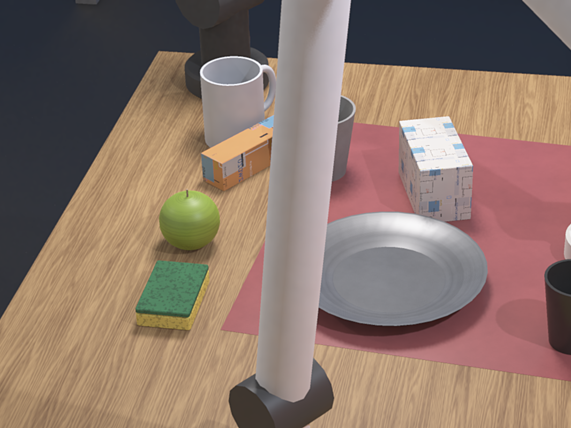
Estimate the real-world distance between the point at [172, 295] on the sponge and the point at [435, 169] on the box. 0.36 m
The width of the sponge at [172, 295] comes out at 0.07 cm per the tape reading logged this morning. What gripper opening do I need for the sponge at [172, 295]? 0.07 cm can't be right. It looks like about 0.07 m.
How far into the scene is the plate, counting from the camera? 1.66 m
